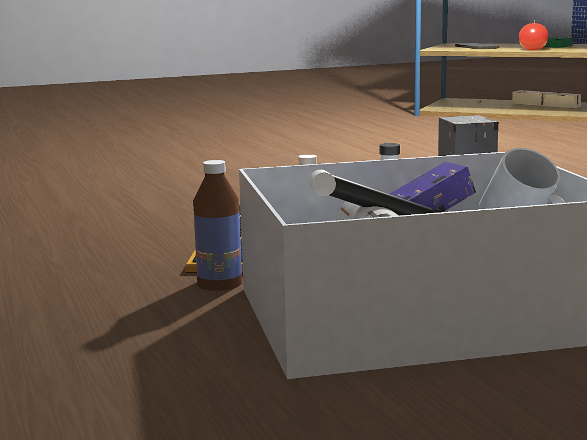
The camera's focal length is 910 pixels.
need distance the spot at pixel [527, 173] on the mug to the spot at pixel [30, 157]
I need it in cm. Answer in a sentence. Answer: In the real scene, the spot at pixel [527, 173] on the mug and the spot at pixel [30, 157] are separated by 148.9 centimetres, point to point.
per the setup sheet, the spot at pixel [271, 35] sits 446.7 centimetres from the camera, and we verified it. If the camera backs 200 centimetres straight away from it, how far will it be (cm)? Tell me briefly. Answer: It works out to 646.7 centimetres.
